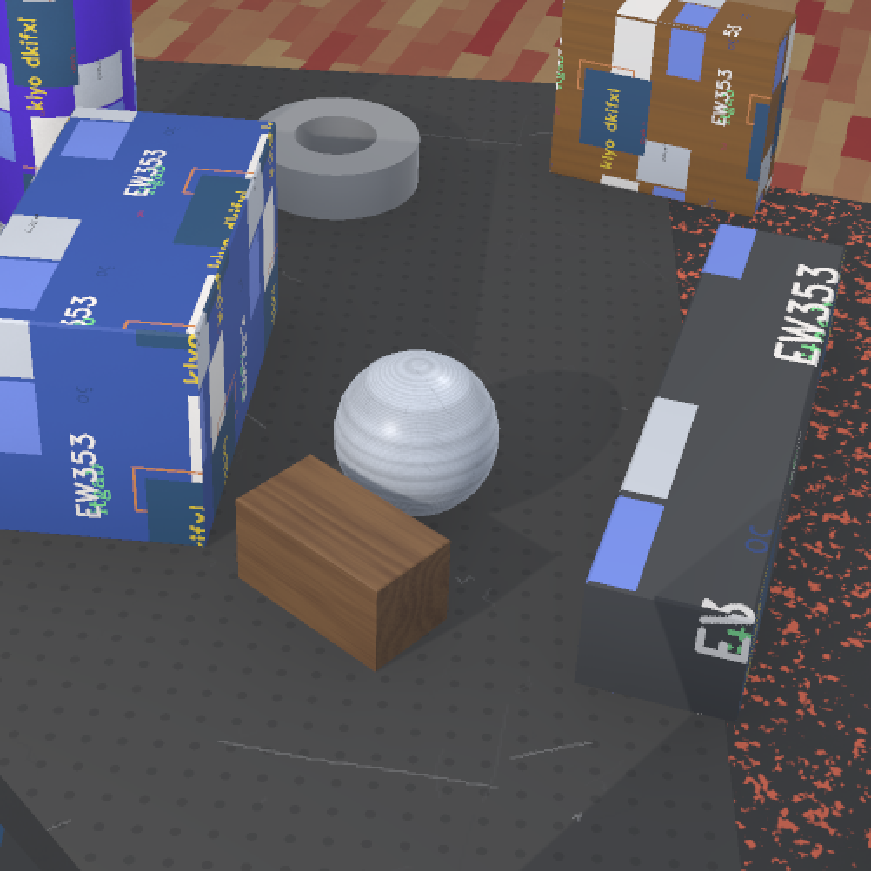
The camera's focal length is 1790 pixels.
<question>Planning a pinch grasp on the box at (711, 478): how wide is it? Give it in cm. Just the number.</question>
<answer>4.3</answer>
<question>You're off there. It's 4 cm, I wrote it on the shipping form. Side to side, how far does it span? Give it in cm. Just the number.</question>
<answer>4</answer>
